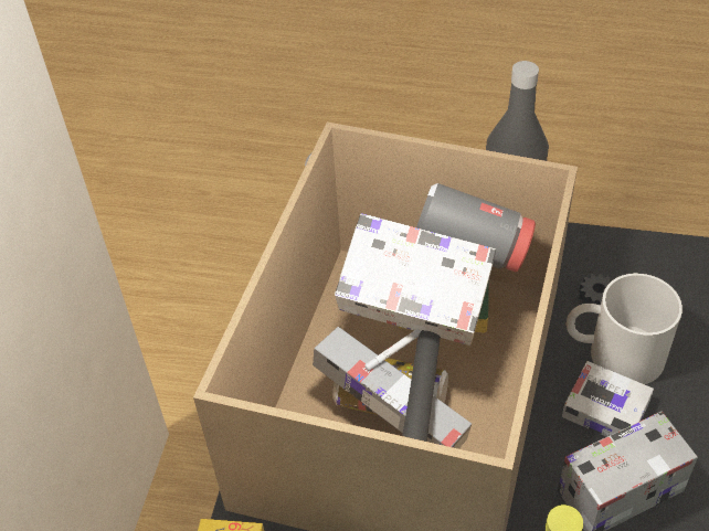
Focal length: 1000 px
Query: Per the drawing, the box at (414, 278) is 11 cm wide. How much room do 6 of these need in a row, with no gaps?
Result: 66 cm
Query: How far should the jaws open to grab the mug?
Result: approximately 10.9 cm
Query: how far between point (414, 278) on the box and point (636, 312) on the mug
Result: approximately 32.9 cm
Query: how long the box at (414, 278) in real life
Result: approximately 15.7 cm
